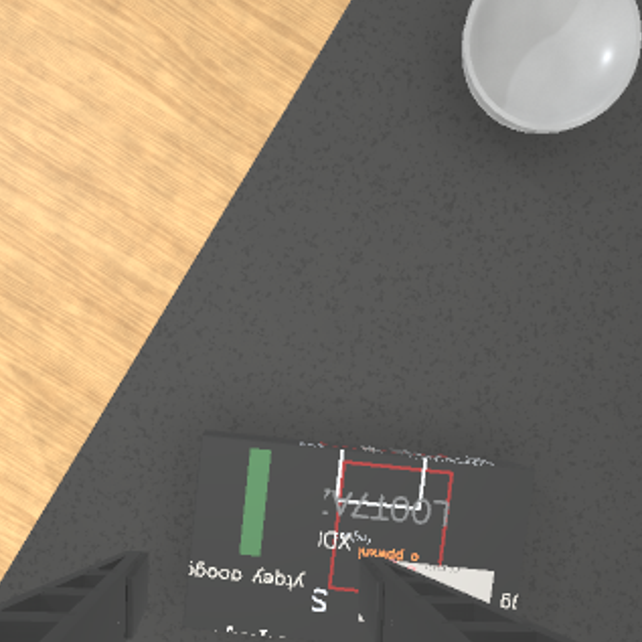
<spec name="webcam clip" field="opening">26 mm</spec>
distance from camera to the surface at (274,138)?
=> Somewhere near 280 mm.
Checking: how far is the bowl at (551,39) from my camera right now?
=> About 310 mm from the camera.
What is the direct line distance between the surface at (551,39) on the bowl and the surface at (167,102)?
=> 840 mm
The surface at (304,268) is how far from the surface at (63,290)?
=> roughly 799 mm
